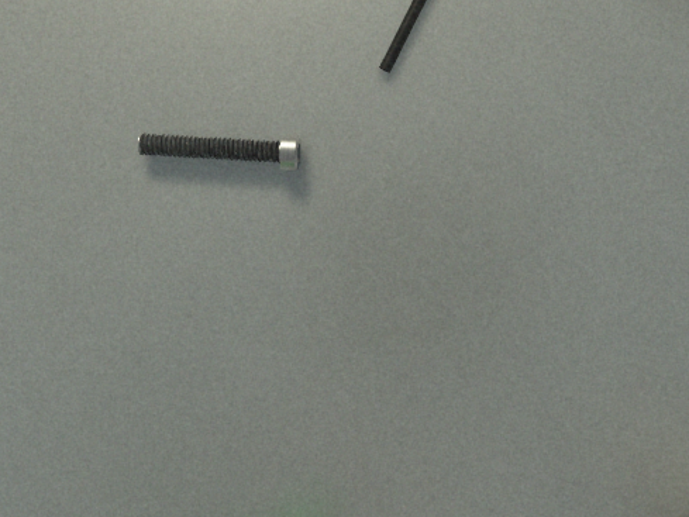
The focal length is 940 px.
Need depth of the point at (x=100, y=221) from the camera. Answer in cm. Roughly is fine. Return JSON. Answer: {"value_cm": 34}
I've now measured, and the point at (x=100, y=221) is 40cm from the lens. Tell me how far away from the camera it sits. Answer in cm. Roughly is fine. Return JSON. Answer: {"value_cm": 40}
